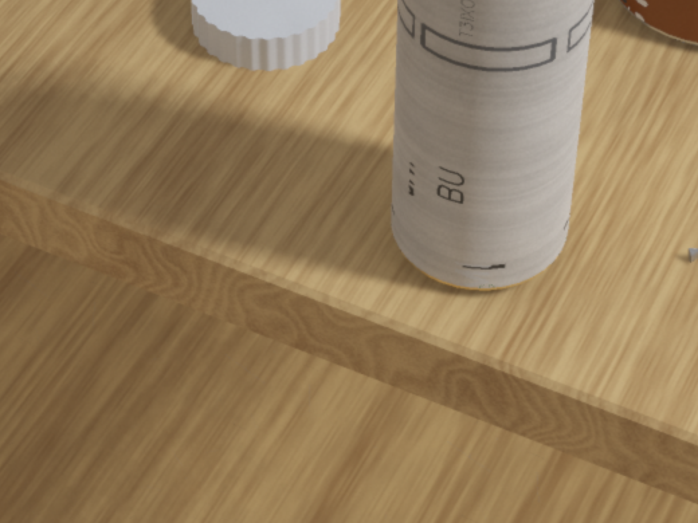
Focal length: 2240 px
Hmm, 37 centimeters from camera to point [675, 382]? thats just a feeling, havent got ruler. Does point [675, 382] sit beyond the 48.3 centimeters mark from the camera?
Yes.
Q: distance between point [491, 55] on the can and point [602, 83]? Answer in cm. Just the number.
14.1
